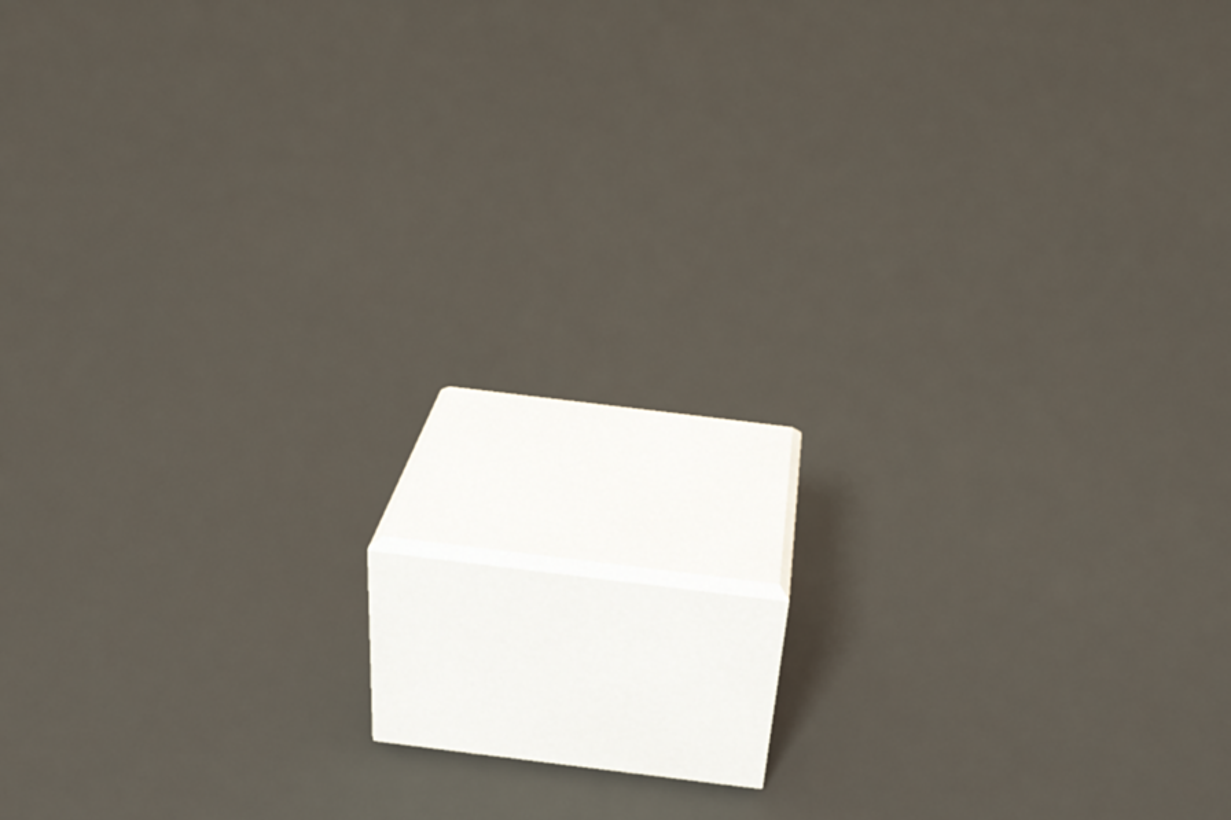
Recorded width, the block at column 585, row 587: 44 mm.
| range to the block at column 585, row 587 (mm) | 175 |
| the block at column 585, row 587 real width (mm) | 44 |
